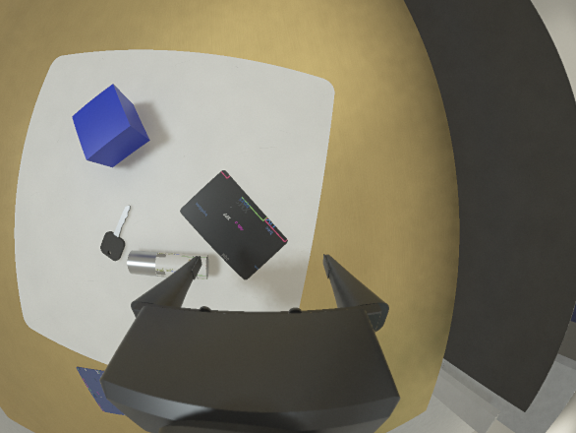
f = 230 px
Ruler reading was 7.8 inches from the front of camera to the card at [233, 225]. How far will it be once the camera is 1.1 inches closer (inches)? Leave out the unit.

6.7

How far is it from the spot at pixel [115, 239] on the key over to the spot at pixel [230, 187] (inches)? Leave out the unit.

4.7

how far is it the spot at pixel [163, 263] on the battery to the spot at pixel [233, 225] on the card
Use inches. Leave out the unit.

2.7

